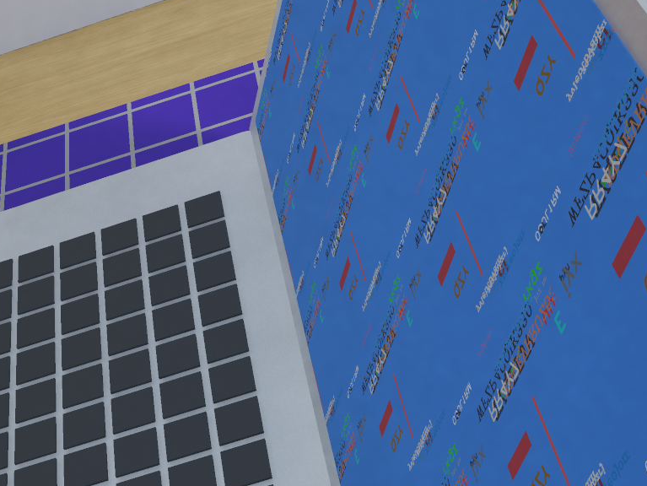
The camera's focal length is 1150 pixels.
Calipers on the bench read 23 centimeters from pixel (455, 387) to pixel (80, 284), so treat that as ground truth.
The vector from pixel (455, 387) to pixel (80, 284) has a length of 23 centimeters.
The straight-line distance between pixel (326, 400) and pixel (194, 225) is 13 centimeters.
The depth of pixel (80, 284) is 47 centimeters.
